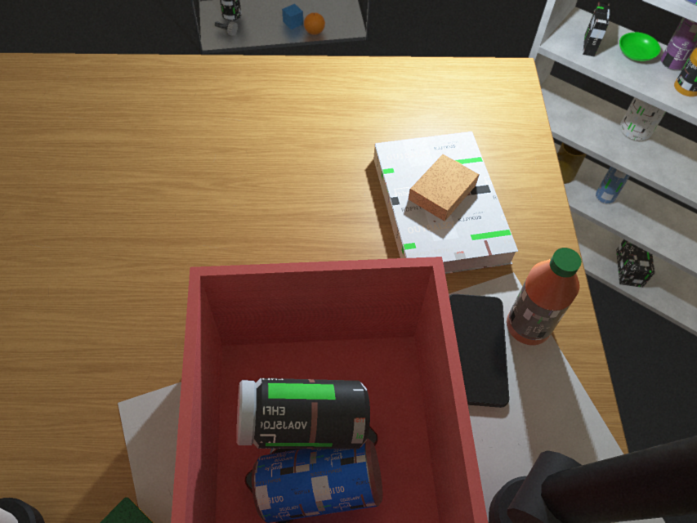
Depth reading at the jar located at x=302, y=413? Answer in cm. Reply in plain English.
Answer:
Approximately 59.4 centimetres.
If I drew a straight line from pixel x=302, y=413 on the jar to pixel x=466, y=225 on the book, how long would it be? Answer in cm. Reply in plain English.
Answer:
~38.6 centimetres
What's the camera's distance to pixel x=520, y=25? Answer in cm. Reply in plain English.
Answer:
Around 248.3 centimetres.
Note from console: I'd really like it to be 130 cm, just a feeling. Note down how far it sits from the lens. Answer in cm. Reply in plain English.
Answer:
Roughly 248.3 centimetres from the viewpoint.
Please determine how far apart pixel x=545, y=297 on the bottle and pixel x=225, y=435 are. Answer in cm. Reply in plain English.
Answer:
Estimated: 39.1 centimetres.
